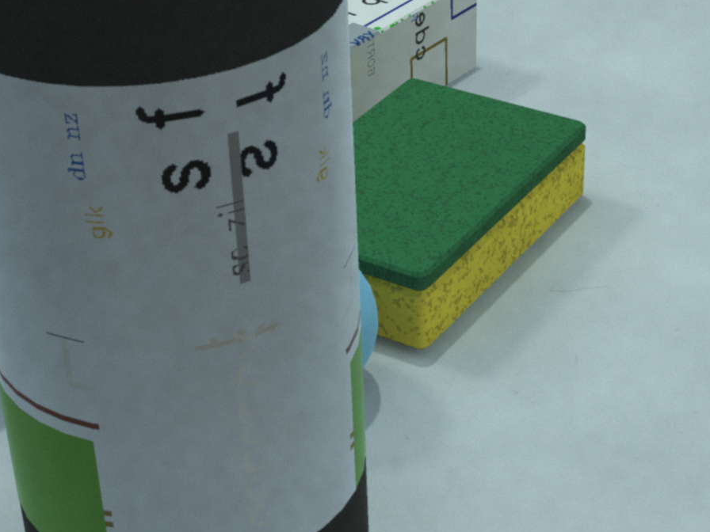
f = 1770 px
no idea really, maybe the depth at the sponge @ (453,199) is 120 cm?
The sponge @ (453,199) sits 50 cm from the camera.
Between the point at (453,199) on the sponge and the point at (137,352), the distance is 19.2 cm.
